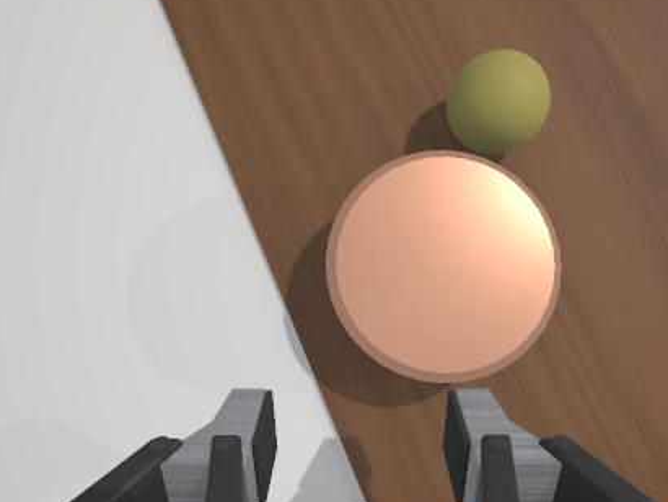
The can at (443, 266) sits 0.154 m from the camera.
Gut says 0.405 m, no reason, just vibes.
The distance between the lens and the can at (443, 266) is 0.154 m.
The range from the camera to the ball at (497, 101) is 0.158 m.
